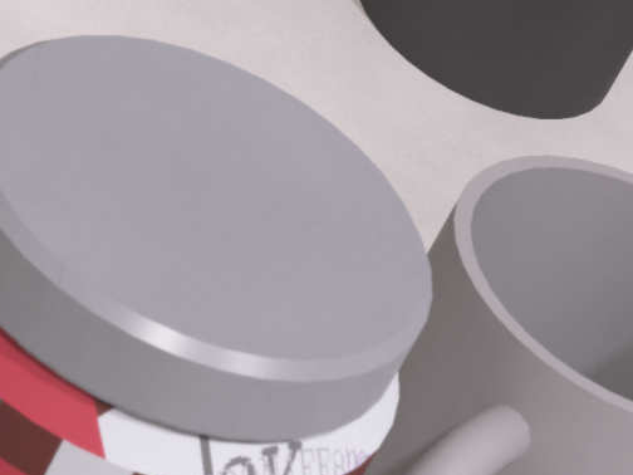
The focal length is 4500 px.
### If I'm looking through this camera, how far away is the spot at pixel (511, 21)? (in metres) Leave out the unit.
0.919

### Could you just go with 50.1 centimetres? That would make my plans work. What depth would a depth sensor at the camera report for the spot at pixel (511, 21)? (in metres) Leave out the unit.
0.919

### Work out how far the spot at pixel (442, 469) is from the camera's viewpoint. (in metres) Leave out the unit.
0.707

